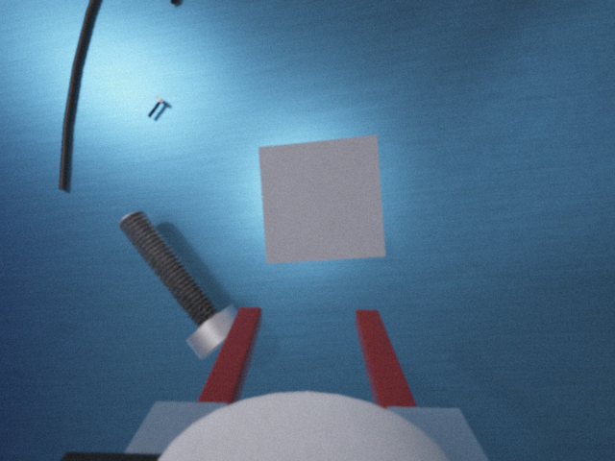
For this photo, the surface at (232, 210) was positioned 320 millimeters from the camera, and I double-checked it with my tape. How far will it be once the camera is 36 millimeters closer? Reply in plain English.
Going by the figure you gave, it's 284 millimeters.
